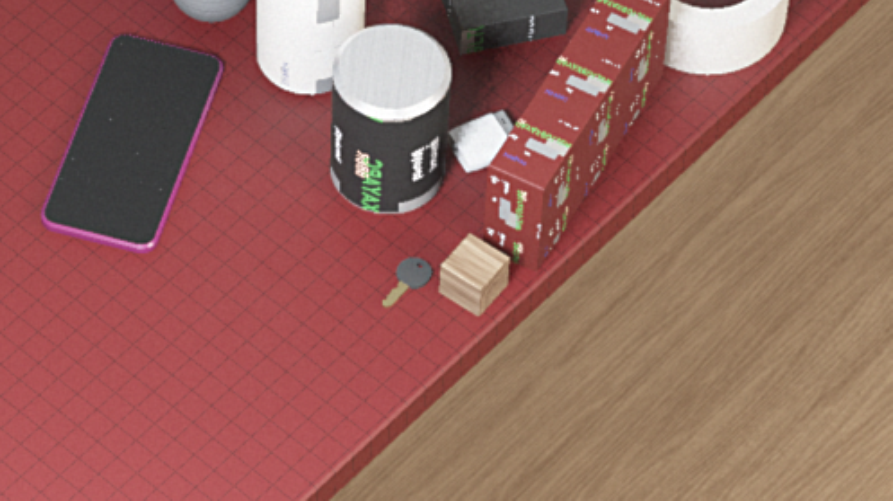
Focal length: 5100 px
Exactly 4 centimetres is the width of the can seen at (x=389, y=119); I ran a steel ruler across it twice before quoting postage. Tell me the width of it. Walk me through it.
Actual span ≈ 4.0 cm, as given
Answer: 4.0 cm
